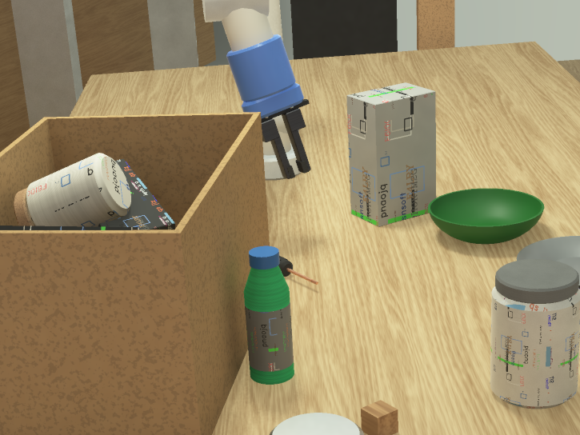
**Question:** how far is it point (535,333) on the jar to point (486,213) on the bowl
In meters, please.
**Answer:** Roughly 0.52 m in a straight line.

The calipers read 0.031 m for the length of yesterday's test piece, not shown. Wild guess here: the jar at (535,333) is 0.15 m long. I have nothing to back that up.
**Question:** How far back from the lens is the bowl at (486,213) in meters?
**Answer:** 1.57 m, roughly.

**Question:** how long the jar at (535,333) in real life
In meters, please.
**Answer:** Around 0.14 m, longest side.

